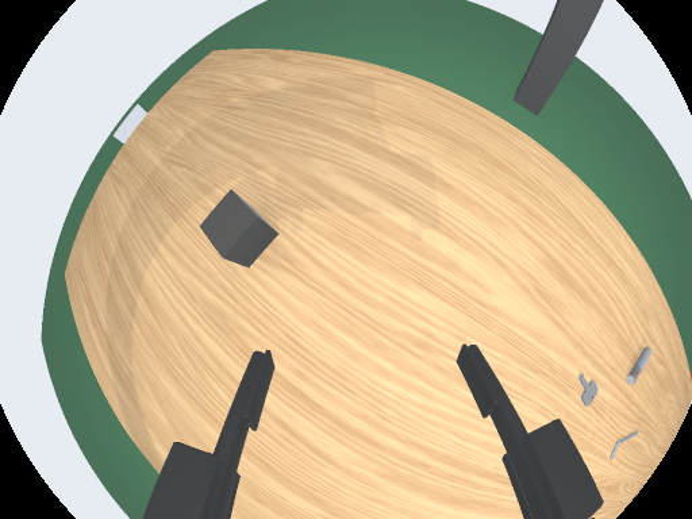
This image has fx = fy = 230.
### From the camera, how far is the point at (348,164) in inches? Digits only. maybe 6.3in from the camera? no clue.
8.4

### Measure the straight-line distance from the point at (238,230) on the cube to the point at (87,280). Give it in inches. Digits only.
16.9

